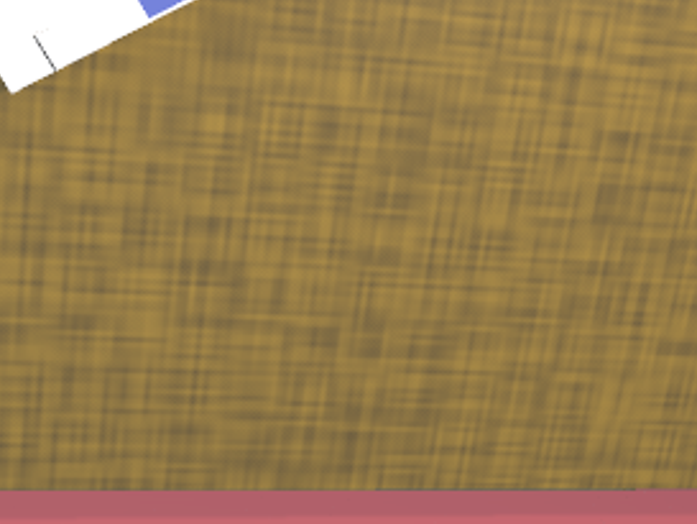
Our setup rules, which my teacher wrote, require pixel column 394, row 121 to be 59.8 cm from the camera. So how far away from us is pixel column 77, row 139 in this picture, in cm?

Estimated at 44.2 cm.

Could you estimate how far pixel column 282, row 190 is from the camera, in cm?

It's about 46 cm away.

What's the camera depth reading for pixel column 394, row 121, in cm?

45.6 cm.

